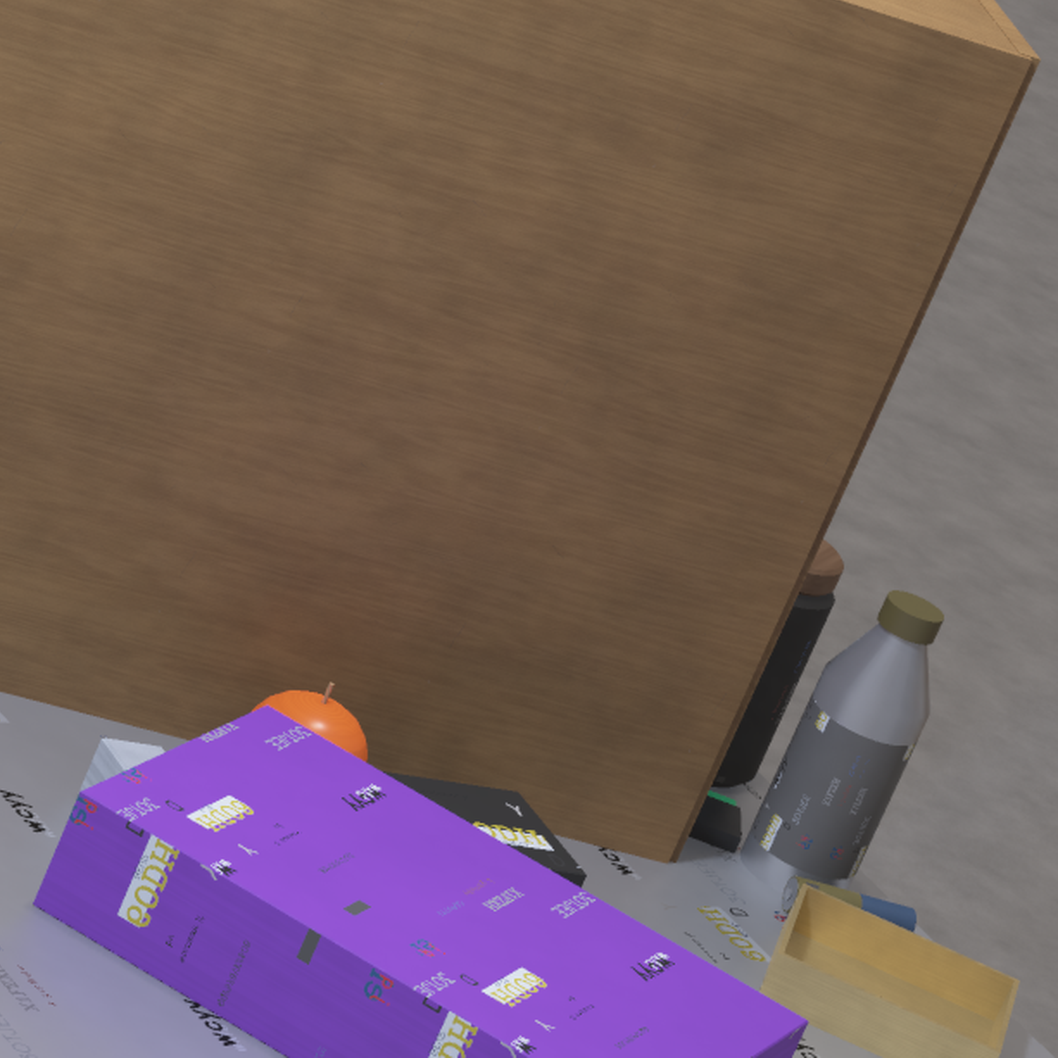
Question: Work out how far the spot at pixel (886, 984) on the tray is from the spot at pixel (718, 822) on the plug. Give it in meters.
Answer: 0.14 m.

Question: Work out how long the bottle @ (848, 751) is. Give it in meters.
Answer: 0.15 m.

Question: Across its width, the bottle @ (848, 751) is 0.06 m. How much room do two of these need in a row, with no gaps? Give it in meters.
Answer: 0.12 m.

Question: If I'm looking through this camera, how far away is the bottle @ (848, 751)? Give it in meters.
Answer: 3.69 m.

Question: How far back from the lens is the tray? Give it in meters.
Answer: 3.66 m.

